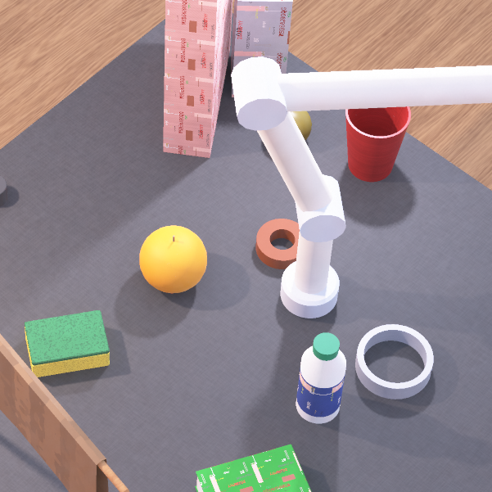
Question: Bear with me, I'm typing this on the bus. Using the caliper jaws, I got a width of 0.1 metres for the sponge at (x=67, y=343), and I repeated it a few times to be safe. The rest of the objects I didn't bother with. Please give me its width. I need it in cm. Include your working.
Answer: Actual size = 10.0 cm (as stated)
Answer: 10.0 cm
